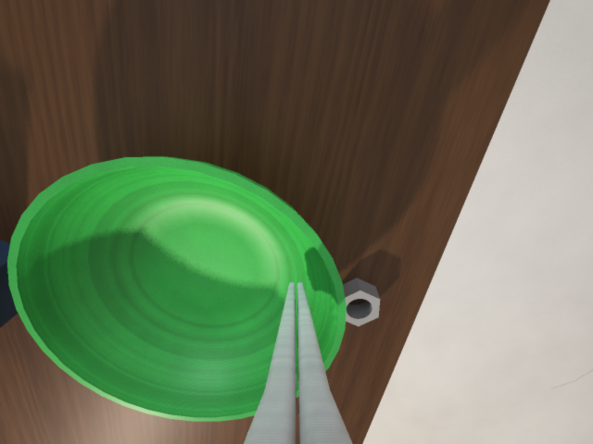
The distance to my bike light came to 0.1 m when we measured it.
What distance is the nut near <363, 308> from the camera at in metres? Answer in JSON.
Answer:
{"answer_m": 0.157}
